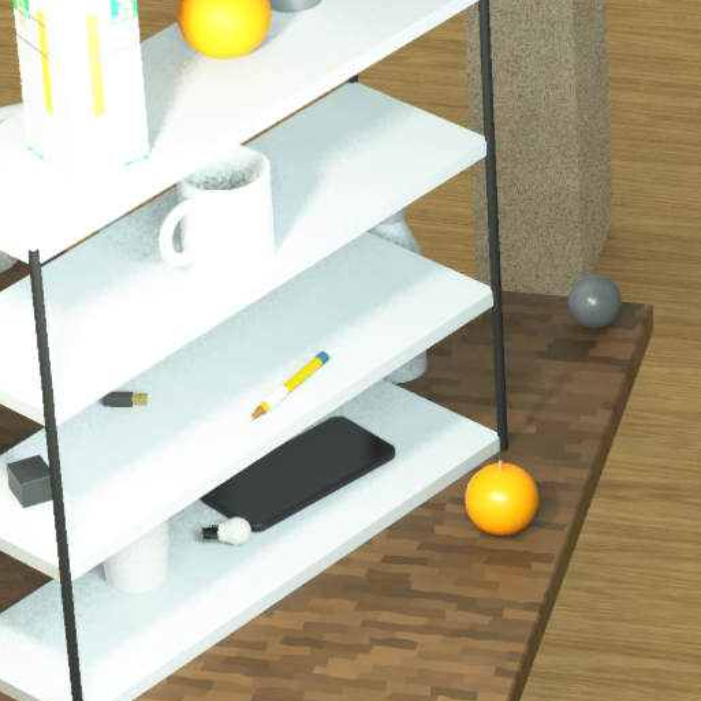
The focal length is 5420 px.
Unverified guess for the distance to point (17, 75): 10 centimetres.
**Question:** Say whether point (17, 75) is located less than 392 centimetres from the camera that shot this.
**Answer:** No

